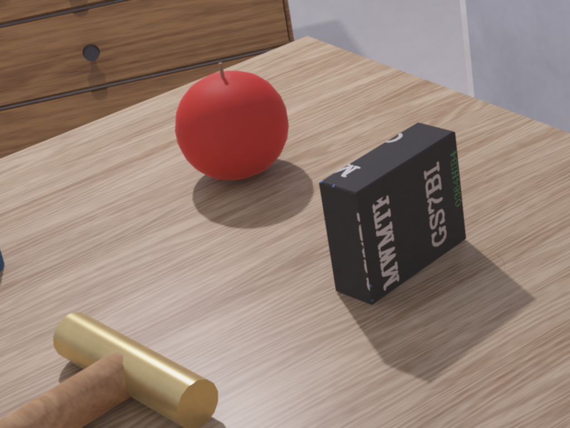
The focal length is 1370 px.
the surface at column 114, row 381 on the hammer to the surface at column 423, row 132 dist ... 22.9 cm
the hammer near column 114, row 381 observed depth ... 70.5 cm
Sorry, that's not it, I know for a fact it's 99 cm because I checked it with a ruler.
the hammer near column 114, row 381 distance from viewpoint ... 99 cm
